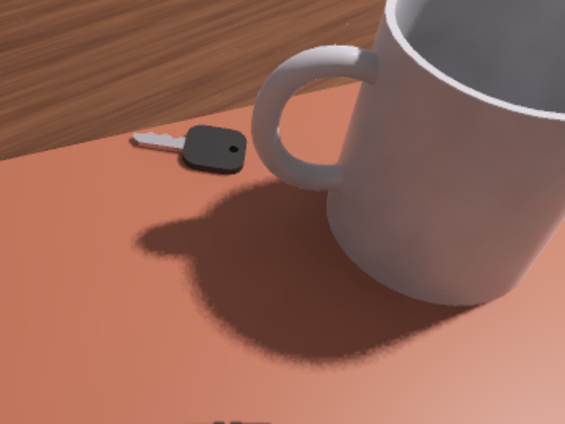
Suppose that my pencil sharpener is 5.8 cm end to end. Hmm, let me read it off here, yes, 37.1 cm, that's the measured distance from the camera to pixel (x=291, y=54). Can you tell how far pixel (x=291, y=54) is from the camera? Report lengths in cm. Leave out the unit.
37.1

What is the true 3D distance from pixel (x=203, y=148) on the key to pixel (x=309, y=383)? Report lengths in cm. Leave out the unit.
11.9

